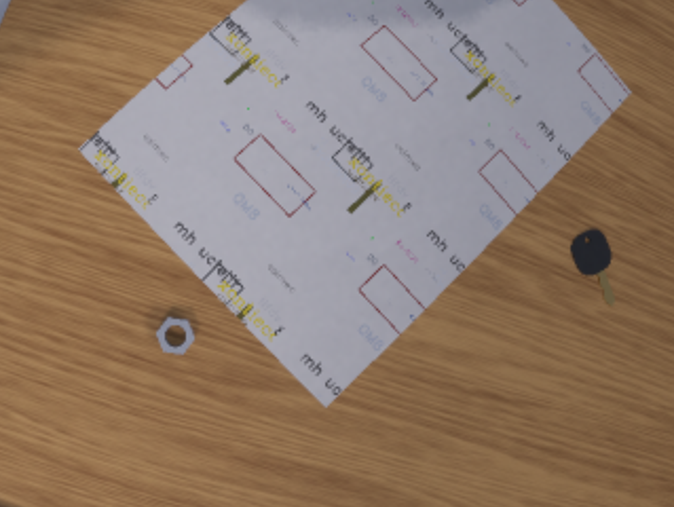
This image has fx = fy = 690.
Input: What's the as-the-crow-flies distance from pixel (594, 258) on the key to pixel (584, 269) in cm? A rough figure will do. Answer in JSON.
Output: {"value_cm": 1}
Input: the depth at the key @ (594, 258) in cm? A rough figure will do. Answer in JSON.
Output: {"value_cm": 43}
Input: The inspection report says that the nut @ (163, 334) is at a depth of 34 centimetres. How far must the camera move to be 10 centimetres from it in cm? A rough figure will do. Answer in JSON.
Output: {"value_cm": 24}
